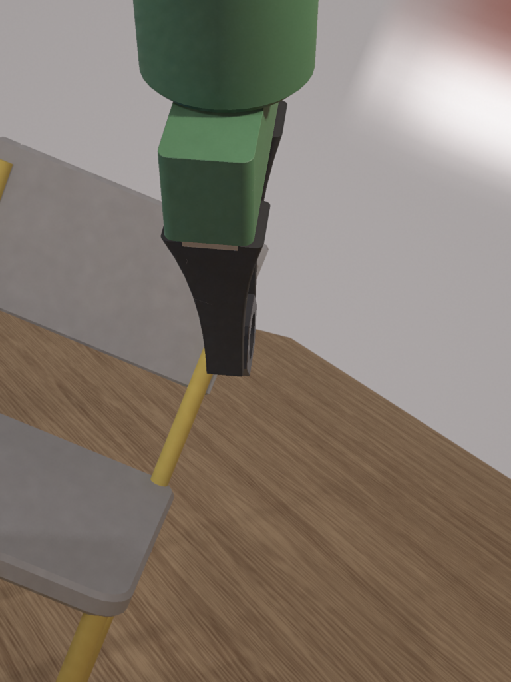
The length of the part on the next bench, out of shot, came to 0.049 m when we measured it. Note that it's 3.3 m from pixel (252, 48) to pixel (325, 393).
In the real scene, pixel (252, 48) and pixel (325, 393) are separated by 3.3 m, point to point.
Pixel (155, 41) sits 0.21 m from the camera.
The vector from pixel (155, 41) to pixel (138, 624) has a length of 1.314 m.
